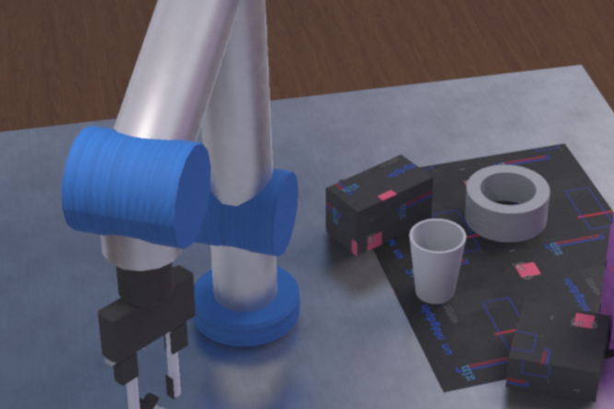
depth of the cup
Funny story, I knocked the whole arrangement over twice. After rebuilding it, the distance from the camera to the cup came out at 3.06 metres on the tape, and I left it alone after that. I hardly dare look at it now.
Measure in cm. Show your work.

Distance = 306.0 cm (as stated)
No estimate is needed, so the answer is 306.0 cm.
